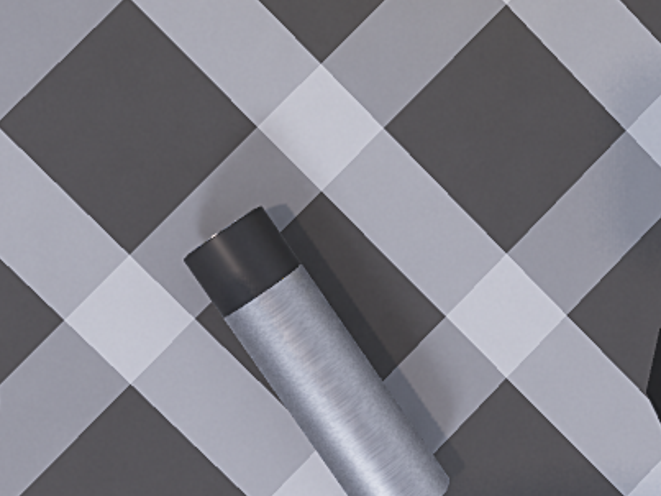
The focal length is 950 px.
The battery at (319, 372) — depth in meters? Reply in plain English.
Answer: The distance from the camera to the battery at (319, 372) is 0.173 m.
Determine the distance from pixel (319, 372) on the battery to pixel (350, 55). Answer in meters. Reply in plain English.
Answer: Taking depth into account, pixel (319, 372) on the battery and pixel (350, 55) are 0.065 m apart.
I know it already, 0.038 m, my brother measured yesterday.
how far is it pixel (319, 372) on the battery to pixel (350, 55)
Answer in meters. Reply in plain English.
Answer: Taking depth into account, pixel (319, 372) on the battery and pixel (350, 55) are 0.038 m apart.
